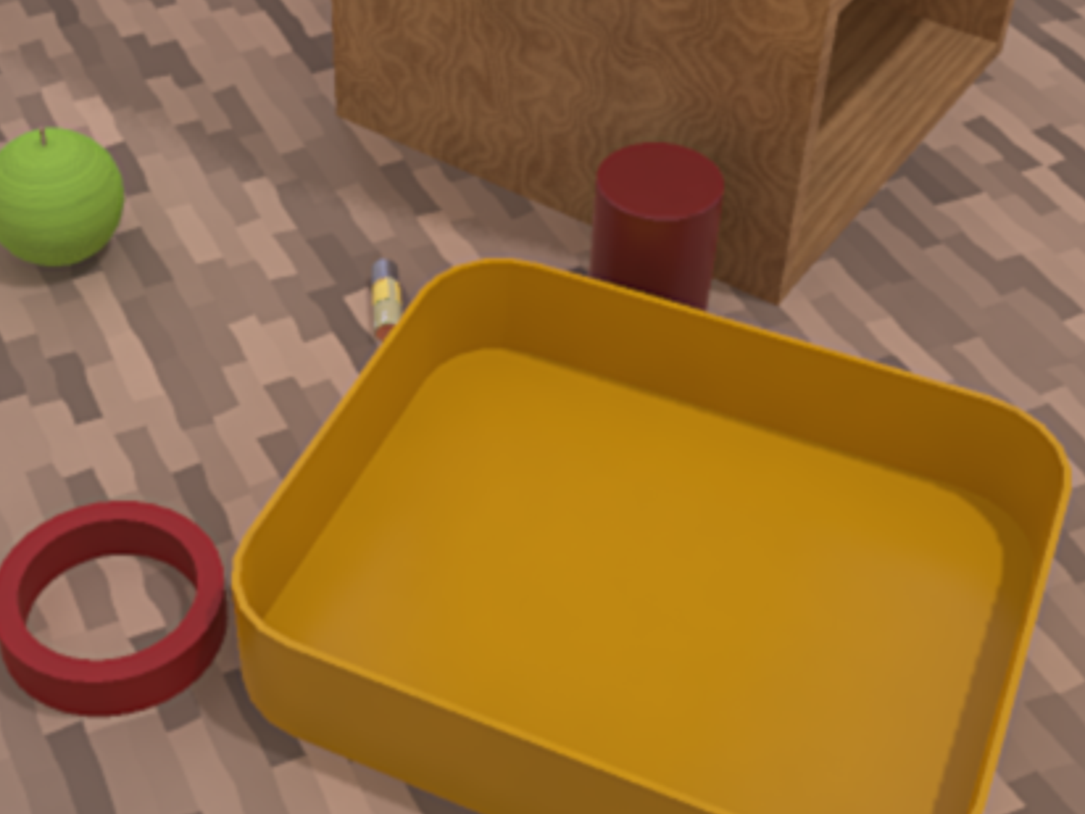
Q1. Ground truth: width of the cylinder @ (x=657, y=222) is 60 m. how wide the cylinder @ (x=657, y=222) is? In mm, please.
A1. Roughly 60 millimeters. The 60 m figure must have the wrong number or unit.

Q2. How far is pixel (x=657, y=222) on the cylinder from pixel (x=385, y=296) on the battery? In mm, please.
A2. About 151 millimeters.

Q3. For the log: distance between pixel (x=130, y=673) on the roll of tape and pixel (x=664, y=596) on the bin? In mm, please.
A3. Straight line: 231 millimeters.

